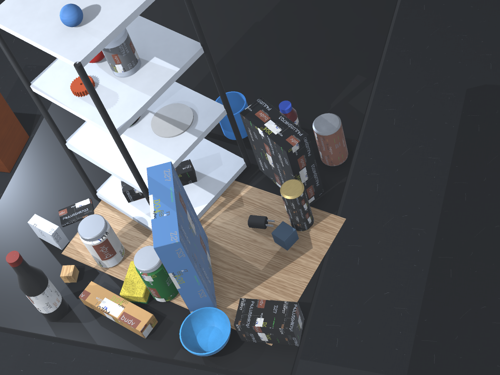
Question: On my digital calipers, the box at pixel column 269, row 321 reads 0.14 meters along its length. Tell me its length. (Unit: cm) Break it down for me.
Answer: Actual size: about 14.0 cm (from the question)
No estimate is needed, so the answer is 14.0 cm.
